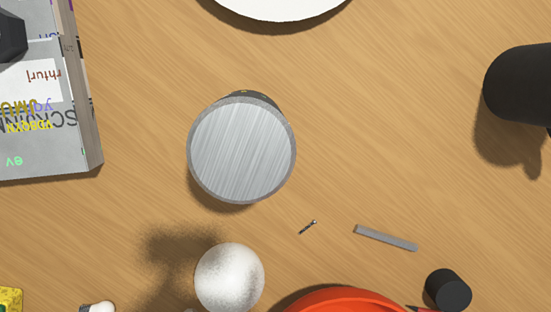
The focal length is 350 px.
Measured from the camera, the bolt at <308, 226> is 362 millimeters away.
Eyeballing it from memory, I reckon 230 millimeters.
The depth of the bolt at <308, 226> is 362 millimeters.
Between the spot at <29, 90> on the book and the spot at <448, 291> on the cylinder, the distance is 429 millimeters.
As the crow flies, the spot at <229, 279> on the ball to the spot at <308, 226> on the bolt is 99 millimeters.
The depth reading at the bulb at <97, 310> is 355 millimeters.
